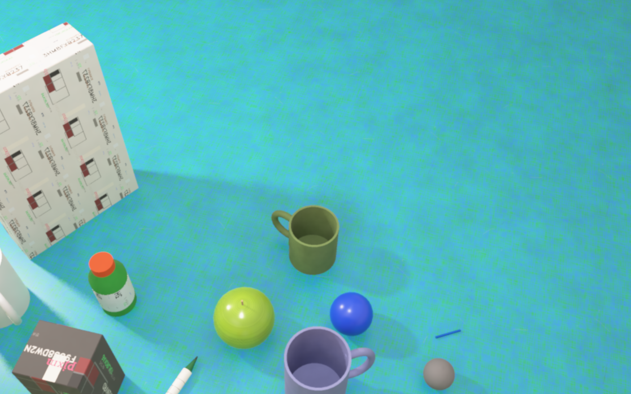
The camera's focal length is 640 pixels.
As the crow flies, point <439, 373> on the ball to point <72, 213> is 0.56 m.
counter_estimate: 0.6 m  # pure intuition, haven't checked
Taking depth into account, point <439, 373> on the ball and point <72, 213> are 0.56 m apart.
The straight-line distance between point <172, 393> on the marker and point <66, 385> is 0.15 m.
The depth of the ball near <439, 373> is 0.8 m.
